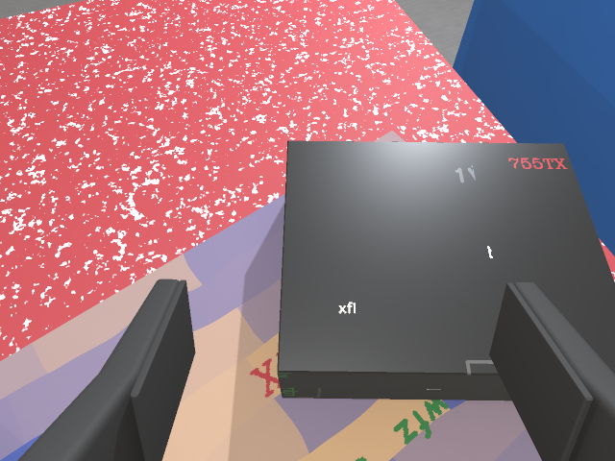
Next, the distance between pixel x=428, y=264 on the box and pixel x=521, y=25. ~21.9 in.
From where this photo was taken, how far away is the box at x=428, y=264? ~10.6 in.
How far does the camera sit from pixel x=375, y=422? ~11.1 in.
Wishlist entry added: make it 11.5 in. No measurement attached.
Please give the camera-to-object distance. ~11.1 in.
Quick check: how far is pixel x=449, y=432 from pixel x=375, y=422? ~1.7 in.
